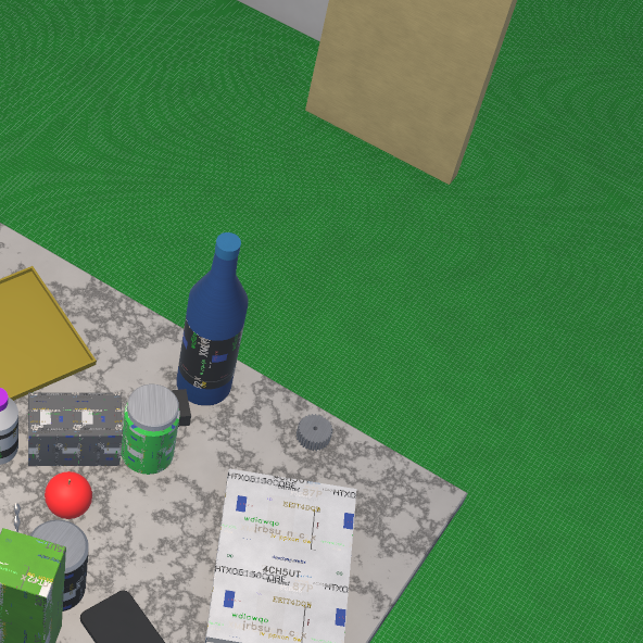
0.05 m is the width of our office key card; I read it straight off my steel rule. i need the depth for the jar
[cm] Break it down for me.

True size ≈ 6.7 cm
Opposite edges: (123, 425), (176, 433)
Apparent size = √((176 - 123)² + (433 - 425)²) = 54 px
Focal length ≈ 1590 px
Depth = focal length · true size / apparent size = 1590 · 6.7 / 54 = 197.3 cm
